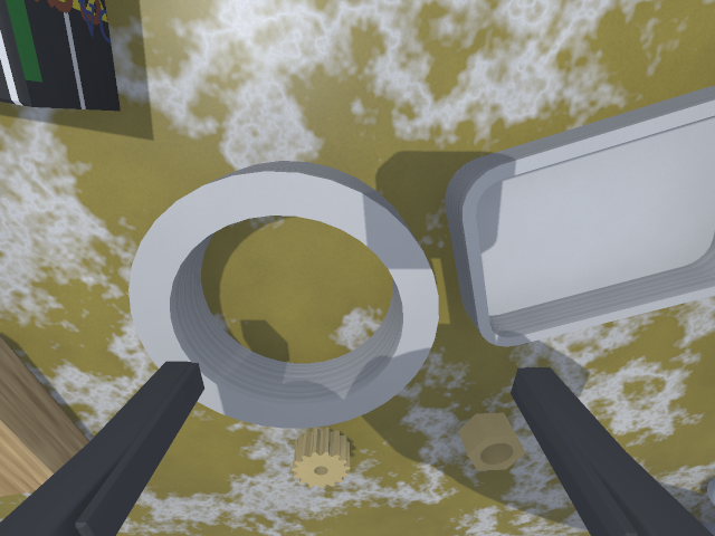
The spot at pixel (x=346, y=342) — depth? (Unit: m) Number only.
0.137
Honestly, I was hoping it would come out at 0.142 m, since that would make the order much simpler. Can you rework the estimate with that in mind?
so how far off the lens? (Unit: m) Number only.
0.137
